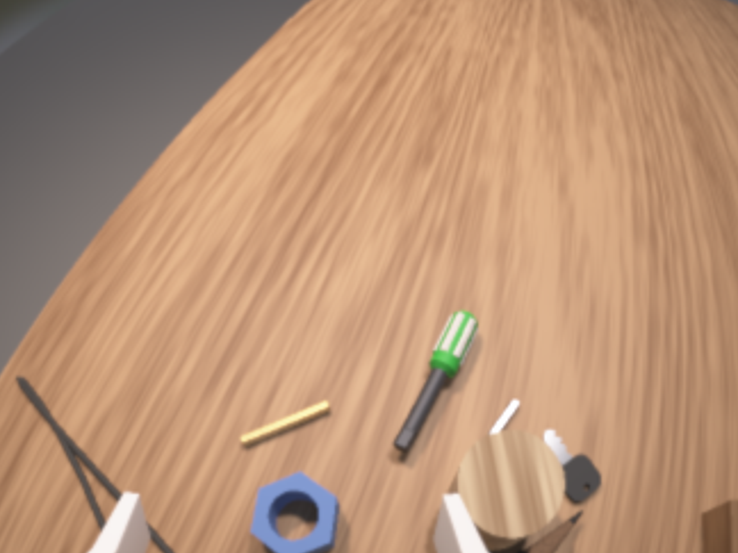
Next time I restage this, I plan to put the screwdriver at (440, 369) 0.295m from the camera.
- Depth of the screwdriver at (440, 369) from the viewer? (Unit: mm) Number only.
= 261
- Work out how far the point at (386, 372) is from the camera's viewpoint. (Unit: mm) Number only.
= 277
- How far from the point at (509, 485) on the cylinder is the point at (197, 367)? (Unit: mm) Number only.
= 193
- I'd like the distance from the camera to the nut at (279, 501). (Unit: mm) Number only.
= 220
